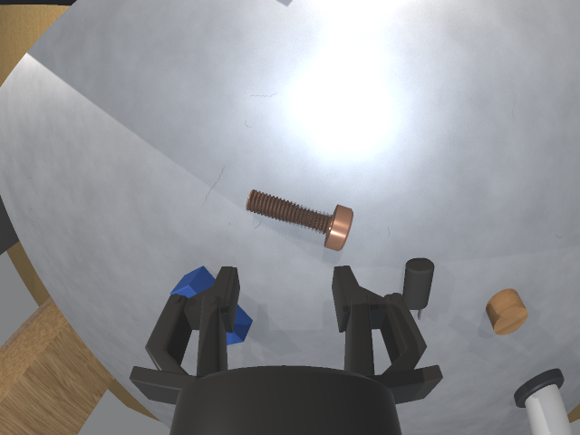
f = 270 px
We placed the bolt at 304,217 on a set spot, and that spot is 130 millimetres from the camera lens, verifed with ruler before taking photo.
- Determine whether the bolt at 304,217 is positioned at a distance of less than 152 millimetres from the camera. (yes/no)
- yes
